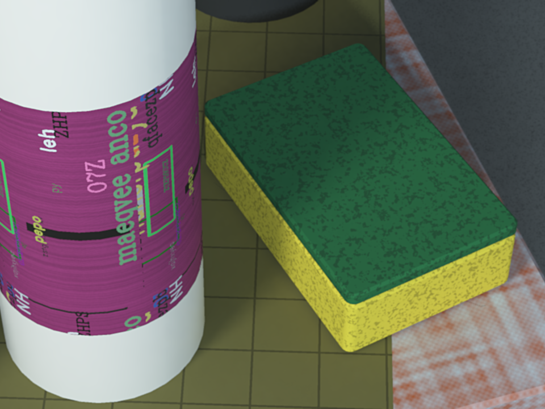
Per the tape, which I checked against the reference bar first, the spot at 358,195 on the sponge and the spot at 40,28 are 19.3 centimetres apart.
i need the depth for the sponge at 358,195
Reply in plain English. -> The camera is 65.5 centimetres from the sponge at 358,195.
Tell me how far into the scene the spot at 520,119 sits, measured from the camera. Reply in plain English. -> The depth is 162 centimetres.
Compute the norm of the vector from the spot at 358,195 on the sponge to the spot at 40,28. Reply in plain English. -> I get 19.3 centimetres.
